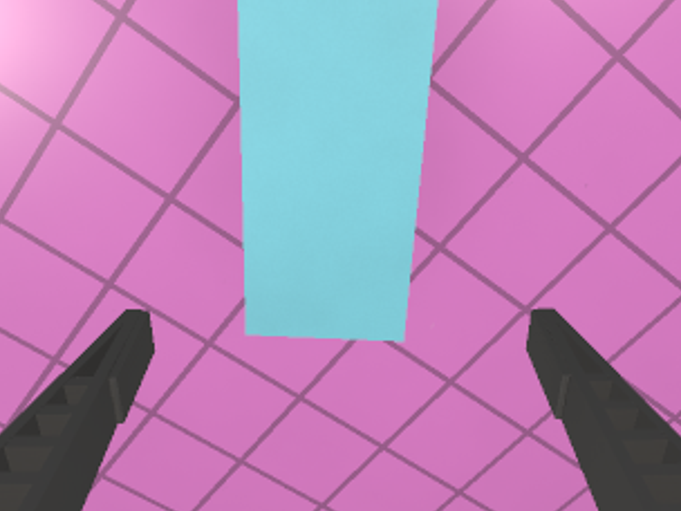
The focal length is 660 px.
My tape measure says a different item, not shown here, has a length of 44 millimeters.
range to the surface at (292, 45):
146 millimeters
